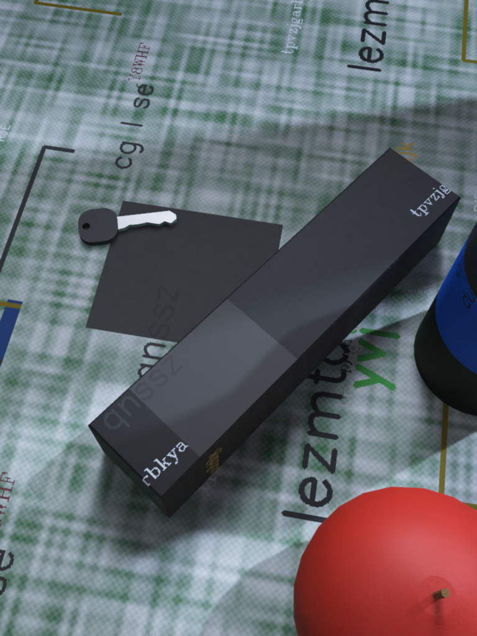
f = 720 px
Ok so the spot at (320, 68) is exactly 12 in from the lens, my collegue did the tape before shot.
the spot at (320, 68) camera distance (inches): 12
